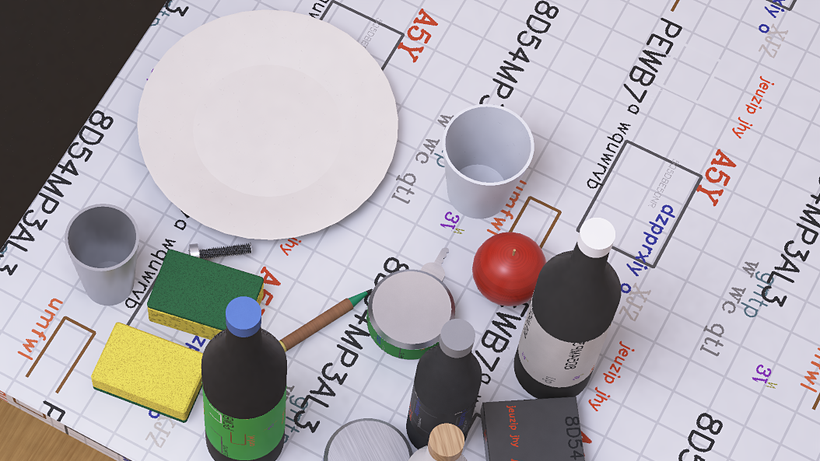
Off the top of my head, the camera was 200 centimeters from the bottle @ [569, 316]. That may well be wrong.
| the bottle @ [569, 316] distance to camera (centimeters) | 190 |
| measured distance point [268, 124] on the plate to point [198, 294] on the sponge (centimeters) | 22 |
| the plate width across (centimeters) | 26 |
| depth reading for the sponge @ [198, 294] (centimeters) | 207 |
